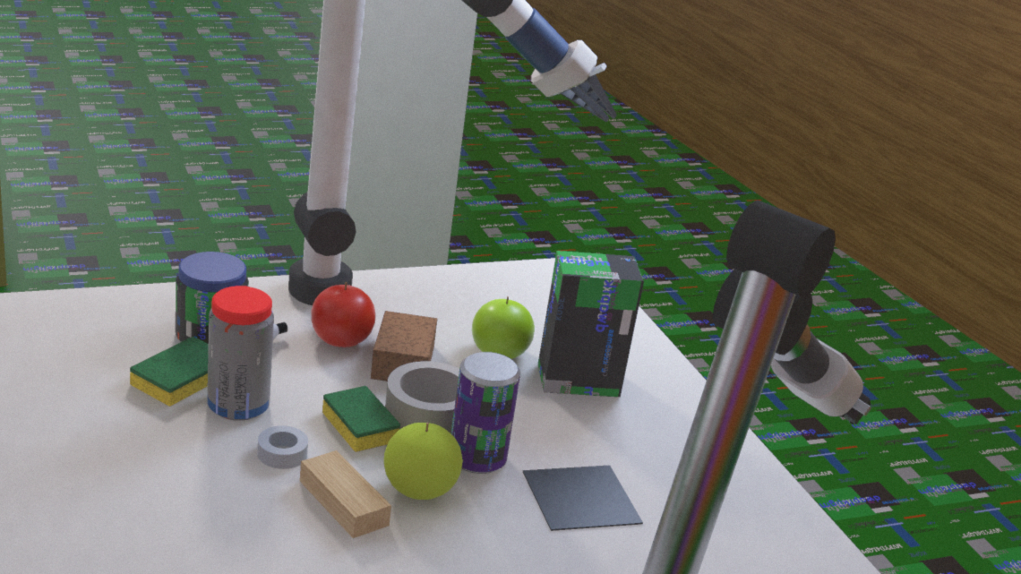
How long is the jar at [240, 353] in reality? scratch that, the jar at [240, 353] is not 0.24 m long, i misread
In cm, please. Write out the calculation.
Depth: about 148.9 cm
Opposite edges: (239, 420), (242, 286)
Size in the image = sqrt((242 - 239)^2 + (420 - 286)^2) = 134 px
Focal length: about 1330 px
Real size = depth * size in the image / focal length = 148.9 * 134 / 1330 = 15.0 cm
